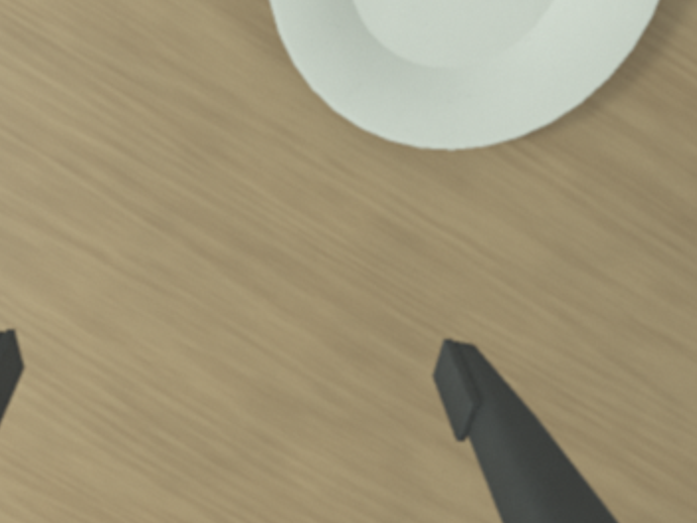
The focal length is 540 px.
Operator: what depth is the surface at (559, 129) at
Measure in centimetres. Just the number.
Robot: 29.2
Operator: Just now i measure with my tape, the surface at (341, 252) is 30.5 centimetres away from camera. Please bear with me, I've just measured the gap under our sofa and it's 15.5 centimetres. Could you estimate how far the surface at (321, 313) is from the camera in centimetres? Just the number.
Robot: 31.8
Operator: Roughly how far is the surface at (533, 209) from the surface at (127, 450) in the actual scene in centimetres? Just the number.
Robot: 27.9
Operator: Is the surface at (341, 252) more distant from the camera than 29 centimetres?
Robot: Yep
